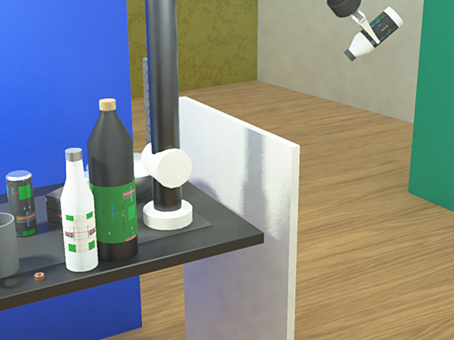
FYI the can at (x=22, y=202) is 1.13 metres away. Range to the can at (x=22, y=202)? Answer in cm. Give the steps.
Depth ≈ 113.0 cm (your figure)
Answer: 113.0 cm
